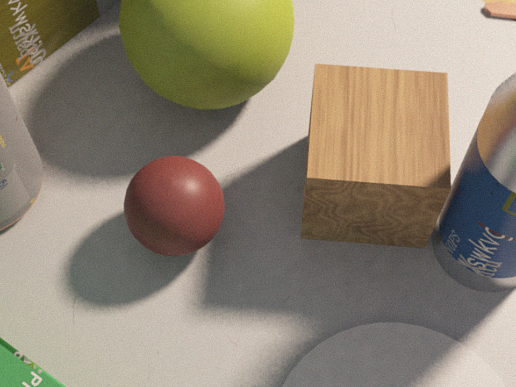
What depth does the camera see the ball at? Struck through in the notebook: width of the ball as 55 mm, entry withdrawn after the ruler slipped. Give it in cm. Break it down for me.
True size ≈ 3.9 cm
Edges: (129, 183), (218, 228)
Size in pixels = √((218 - 129)² + (228 - 183)²) = 100 px
Focal length ≈ 790 px
Distance from the camera = focal length × true size / size in pixels = 790 × 3.9 / 100 = 30.8 cm
